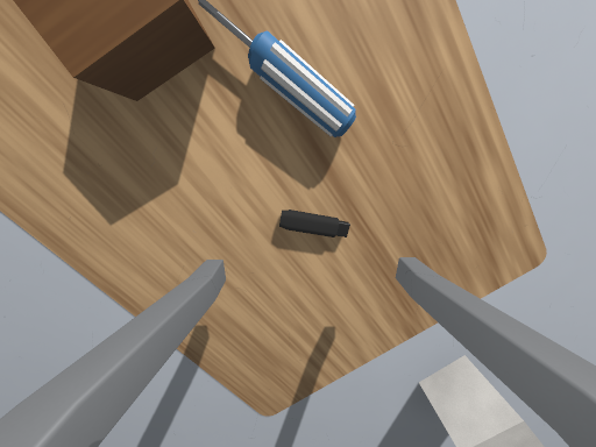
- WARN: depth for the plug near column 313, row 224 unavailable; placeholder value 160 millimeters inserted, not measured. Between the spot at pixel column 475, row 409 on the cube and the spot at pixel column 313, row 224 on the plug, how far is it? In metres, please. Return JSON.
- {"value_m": 0.211}
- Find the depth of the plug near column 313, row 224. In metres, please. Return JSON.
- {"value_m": 0.142}
